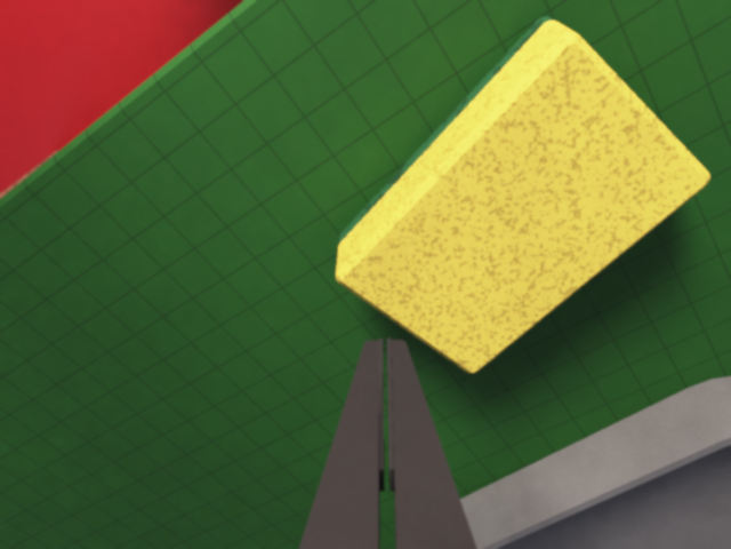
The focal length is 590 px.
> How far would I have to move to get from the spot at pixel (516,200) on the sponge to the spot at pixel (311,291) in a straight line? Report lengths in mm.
82mm
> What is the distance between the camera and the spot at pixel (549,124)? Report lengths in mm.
149mm
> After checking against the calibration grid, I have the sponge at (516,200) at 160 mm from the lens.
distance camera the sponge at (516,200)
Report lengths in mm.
160mm
